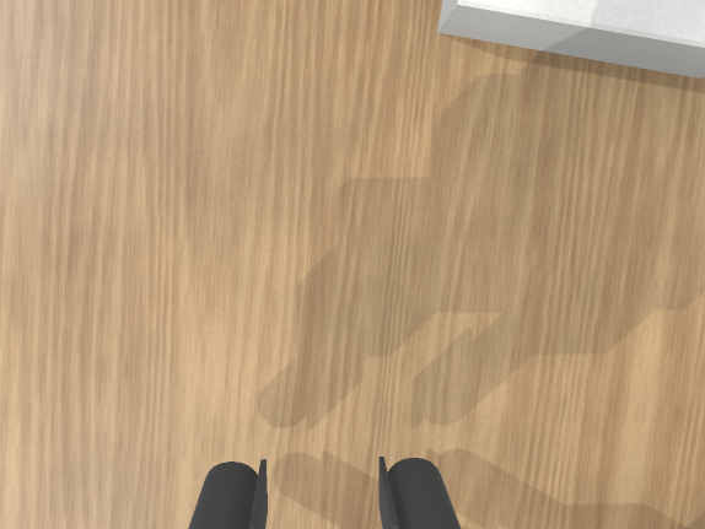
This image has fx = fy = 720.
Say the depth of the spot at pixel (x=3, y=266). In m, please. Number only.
0.174
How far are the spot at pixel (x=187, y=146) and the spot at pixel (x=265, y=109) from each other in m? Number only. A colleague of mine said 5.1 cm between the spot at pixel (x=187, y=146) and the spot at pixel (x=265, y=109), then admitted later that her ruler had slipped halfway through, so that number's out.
0.021
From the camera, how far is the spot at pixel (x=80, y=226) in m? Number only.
0.174
